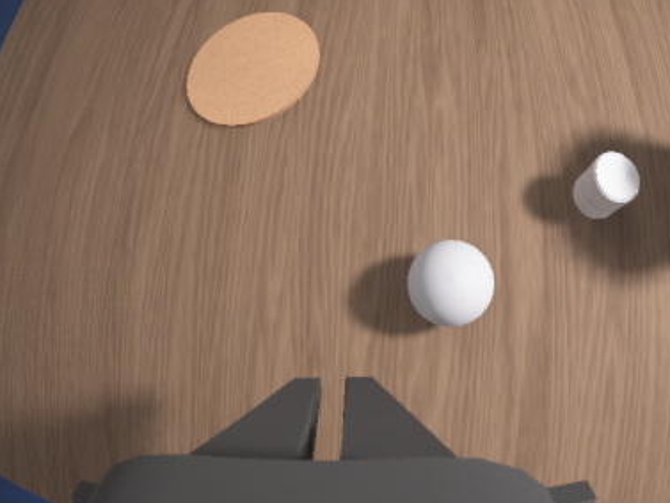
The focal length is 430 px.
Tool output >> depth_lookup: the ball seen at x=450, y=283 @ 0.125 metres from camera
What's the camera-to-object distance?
0.125 metres
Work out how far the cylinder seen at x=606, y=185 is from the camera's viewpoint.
0.125 metres
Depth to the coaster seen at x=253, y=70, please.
0.186 metres
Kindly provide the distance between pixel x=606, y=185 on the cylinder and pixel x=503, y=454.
0.104 metres
